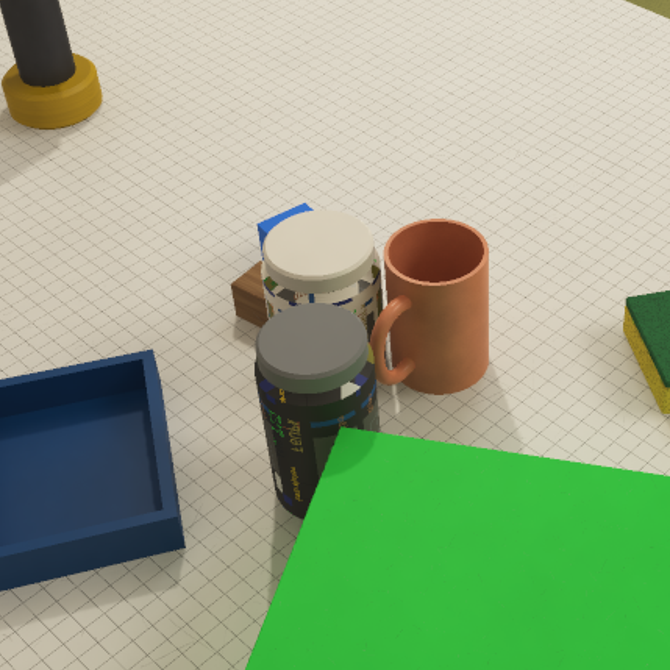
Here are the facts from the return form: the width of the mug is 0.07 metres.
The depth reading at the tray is 0.81 metres.
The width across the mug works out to 0.07 metres.
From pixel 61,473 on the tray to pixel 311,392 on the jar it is 0.213 metres.
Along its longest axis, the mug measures 0.118 metres.
